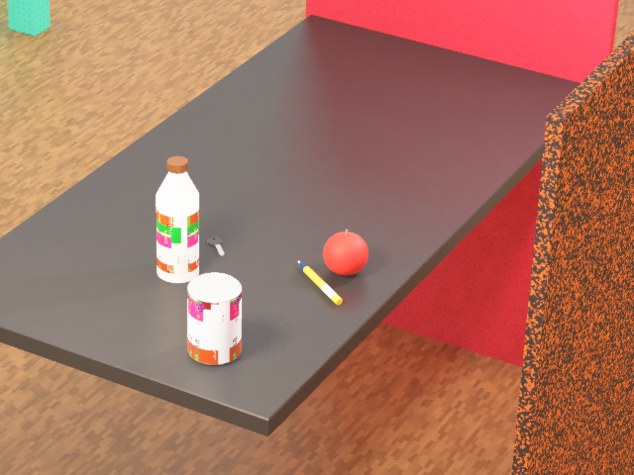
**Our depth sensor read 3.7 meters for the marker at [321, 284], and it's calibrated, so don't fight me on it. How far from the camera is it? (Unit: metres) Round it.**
3.7

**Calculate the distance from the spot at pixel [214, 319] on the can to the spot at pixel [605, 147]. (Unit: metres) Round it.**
0.8

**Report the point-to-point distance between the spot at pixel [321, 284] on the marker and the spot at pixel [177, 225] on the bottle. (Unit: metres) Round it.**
0.3

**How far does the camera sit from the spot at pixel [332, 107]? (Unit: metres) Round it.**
4.3

